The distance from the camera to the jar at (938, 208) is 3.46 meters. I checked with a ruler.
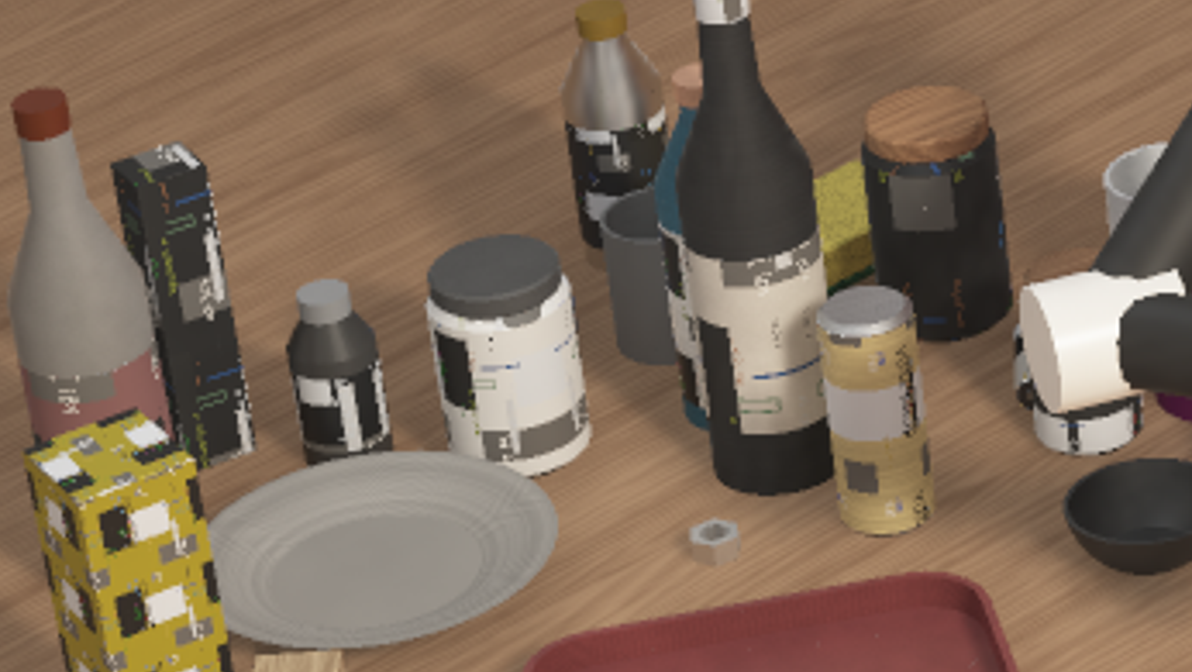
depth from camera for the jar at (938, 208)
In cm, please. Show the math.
Distance from the camera = 346.0 cm, as given
So the depth is 346.0 cm.
